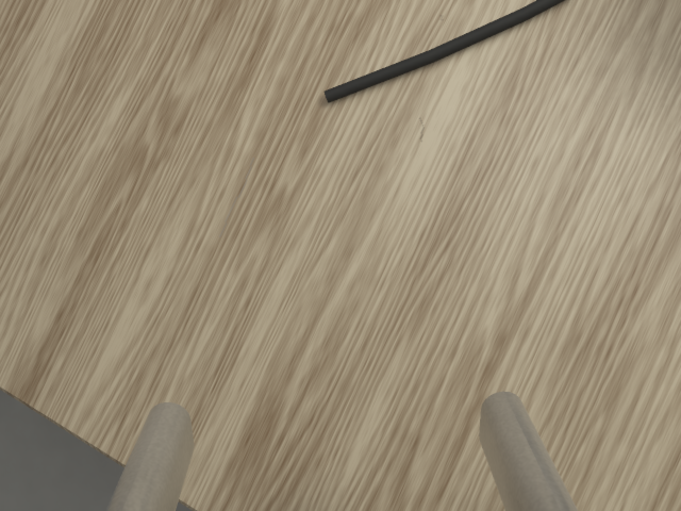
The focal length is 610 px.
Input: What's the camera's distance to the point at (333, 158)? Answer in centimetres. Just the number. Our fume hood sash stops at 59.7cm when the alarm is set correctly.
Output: 25.3
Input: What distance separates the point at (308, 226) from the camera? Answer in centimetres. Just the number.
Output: 25.1
